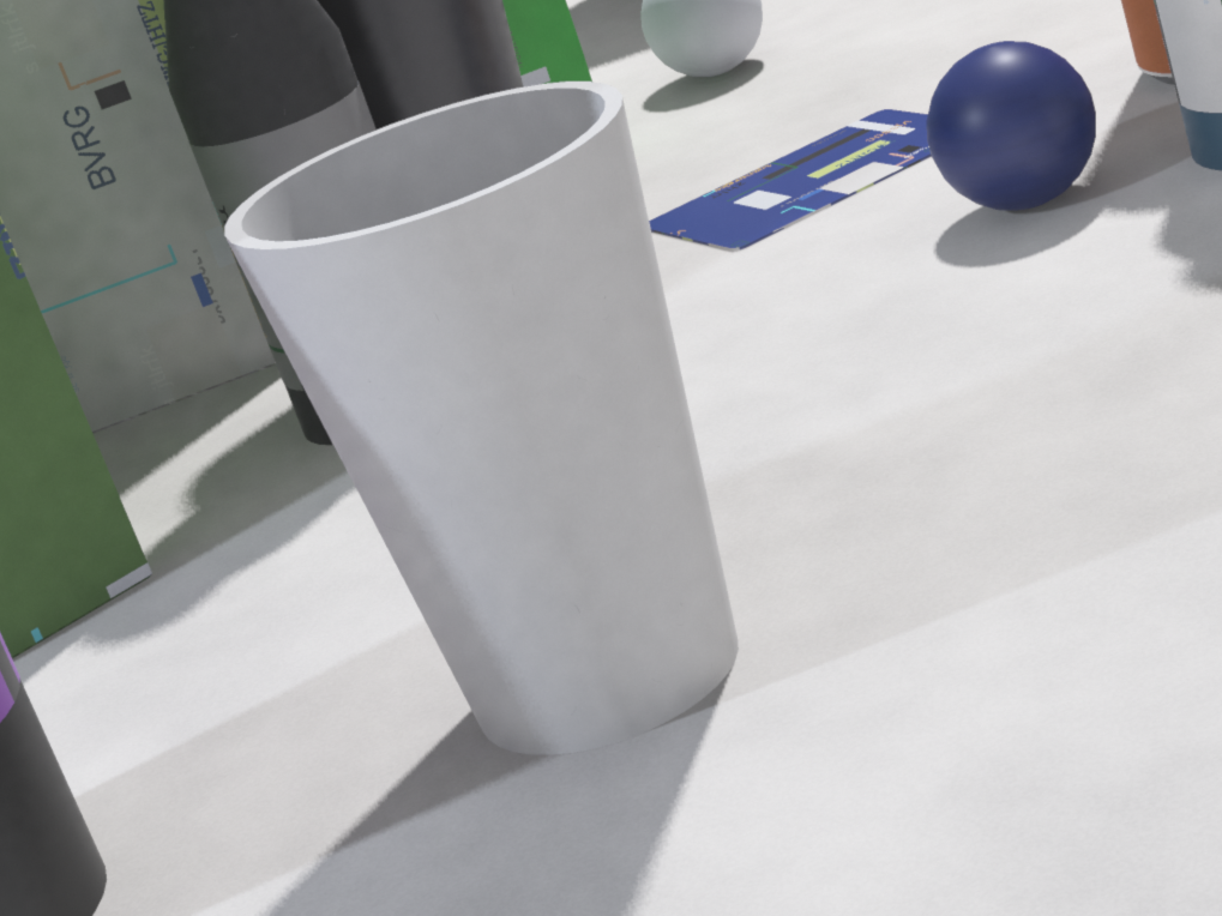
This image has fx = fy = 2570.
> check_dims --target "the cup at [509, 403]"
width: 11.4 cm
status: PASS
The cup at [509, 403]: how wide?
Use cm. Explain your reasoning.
Real span ≈ 11.4 cm (from the question)
So the width is 11.4 cm.
